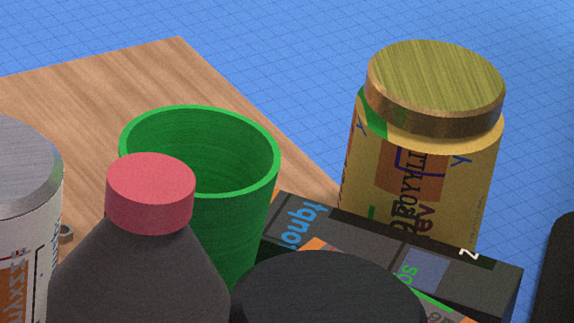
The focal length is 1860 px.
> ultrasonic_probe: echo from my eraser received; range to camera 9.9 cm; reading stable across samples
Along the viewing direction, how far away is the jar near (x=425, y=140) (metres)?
0.818 metres.
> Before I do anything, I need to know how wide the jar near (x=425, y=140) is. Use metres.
0.067 metres.
